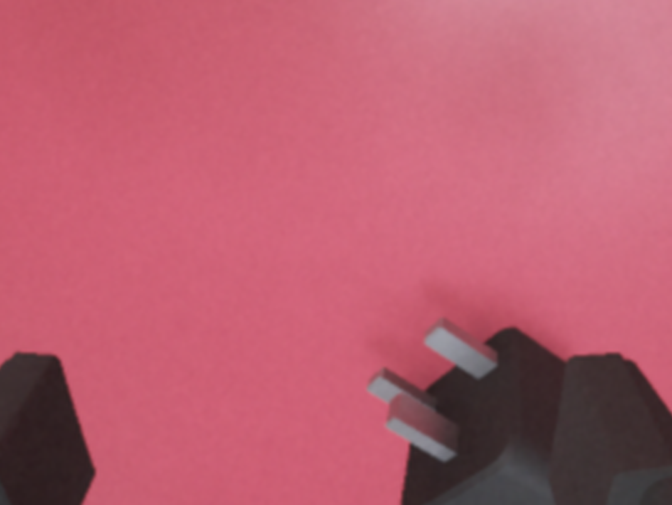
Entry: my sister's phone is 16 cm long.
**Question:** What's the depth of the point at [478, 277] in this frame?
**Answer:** That's 15.6 cm.

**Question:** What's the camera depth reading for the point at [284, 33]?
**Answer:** Looks like 13.2 cm.

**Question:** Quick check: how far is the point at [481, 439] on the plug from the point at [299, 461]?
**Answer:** Straight line: 8.7 cm.

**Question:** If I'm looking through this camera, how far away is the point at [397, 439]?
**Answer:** Roughly 19.6 cm from the viewpoint.

